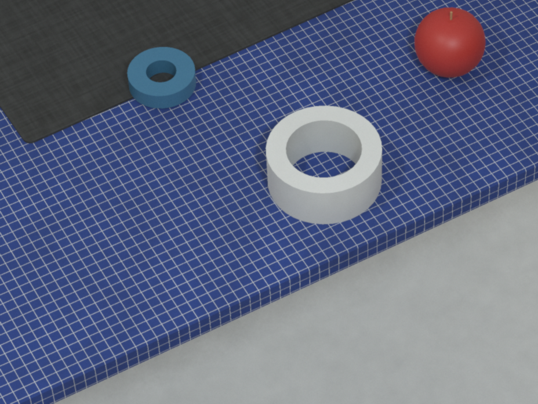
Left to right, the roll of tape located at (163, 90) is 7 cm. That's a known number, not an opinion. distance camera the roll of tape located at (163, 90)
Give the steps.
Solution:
Real size = 7.0 cm (your figure)
Edges: (128, 77), (195, 77)
Apparent size = 195 - 128 = 67 px
Focal length ≈ 2000 px
Depth = focal length · real size / apparent size = 2000 · 7.0 / 67 = 209.0 cm
